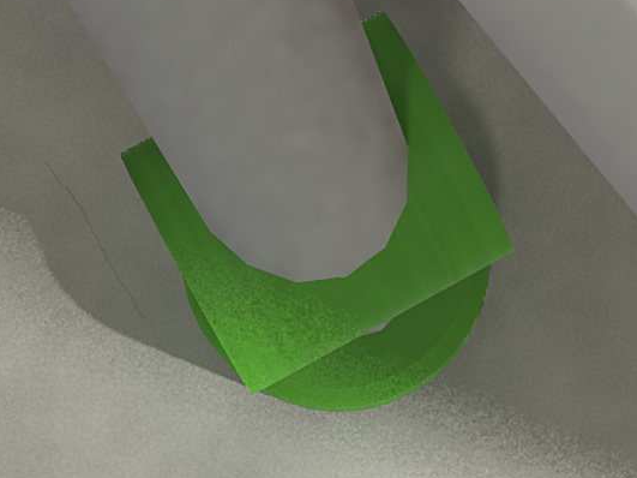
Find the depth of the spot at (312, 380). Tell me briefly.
84.7 cm.
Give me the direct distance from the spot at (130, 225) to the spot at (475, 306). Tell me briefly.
It's about 8.9 cm.
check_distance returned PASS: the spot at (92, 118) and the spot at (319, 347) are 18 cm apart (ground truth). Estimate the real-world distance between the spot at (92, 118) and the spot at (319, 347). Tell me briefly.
It comes to 18 cm.
